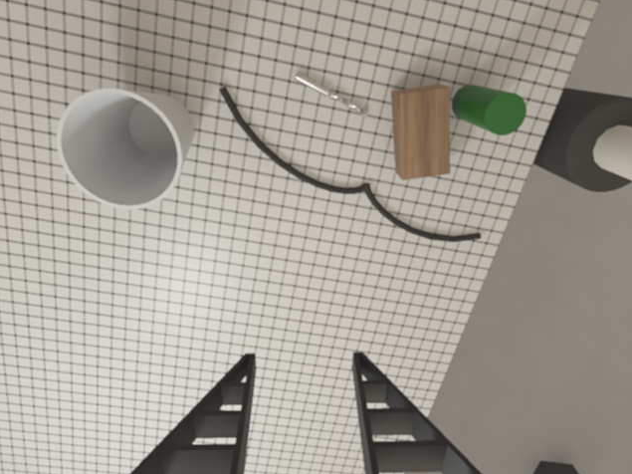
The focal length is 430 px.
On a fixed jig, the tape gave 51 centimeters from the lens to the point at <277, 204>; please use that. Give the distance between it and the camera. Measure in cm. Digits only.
51
